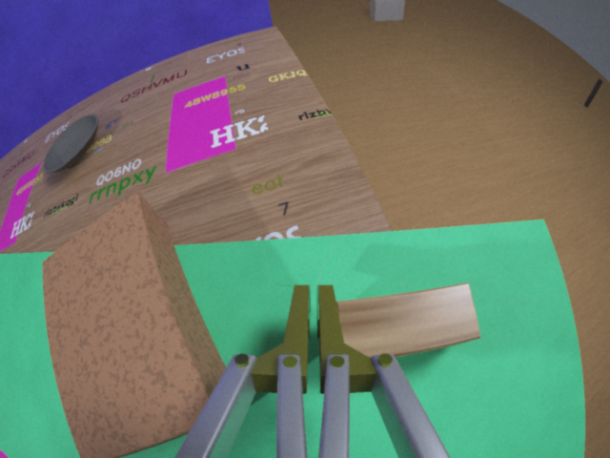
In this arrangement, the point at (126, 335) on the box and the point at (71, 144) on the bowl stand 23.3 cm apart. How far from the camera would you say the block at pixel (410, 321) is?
It's 8.2 cm away.
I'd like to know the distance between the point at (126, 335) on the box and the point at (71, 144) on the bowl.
23.3 cm, going by the figure you gave.
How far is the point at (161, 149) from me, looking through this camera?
The camera is 17.6 cm from the point at (161, 149).
